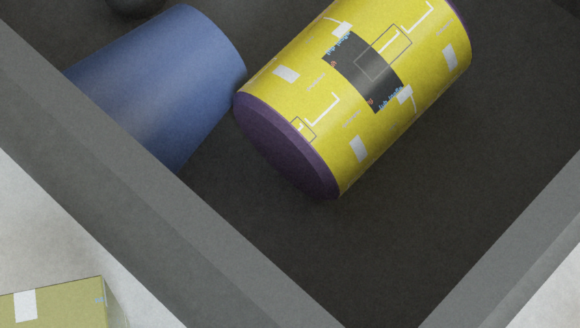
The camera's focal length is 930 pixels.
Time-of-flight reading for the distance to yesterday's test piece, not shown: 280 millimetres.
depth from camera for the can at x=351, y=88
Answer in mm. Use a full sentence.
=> Along the camera's viewing axis, the can at x=351, y=88 is 442 millimetres out.
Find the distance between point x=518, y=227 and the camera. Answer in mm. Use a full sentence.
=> The distance from the camera to point x=518, y=227 is 309 millimetres.
